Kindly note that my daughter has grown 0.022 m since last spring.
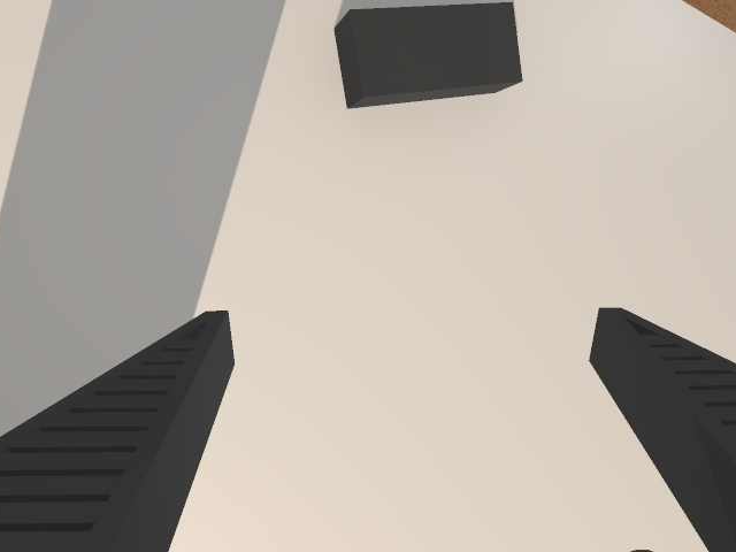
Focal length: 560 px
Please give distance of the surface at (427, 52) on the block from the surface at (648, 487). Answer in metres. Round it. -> 0.27 m
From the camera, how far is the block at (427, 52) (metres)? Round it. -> 0.23 m
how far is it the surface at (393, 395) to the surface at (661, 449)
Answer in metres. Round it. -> 0.18 m
